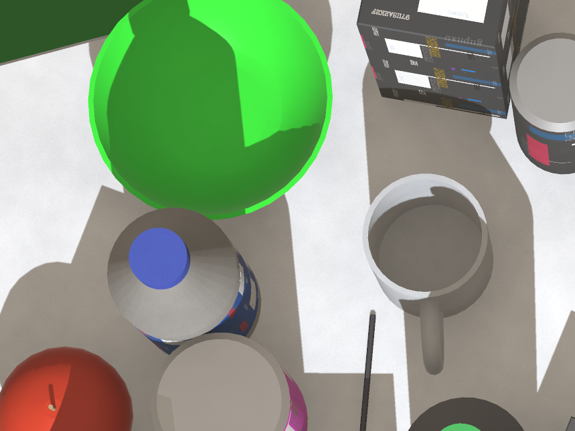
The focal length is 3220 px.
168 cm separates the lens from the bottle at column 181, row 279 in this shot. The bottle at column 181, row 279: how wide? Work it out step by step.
Distance from the camera = 168.0 cm (your figure)
Edges: (132, 324), (234, 247)
Span in the image = sqrt((234 - 132)**2 + (324 - 247)**2) = 128 px
Physical span = distance from the camera * span in the image / focal length = 168.0 * 128 / 3220 = 6.7 cm
